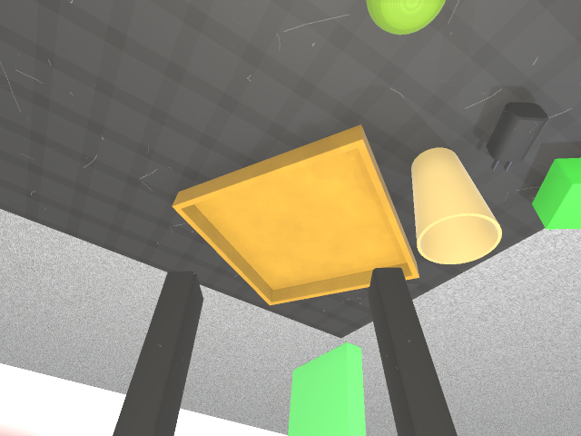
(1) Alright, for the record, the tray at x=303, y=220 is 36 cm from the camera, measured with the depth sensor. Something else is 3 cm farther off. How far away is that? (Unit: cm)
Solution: 39 cm.
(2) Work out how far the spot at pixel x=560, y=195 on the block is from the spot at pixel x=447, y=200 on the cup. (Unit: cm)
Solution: 11.5 cm.
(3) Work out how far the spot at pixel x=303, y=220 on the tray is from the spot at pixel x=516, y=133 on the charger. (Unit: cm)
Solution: 19.4 cm.
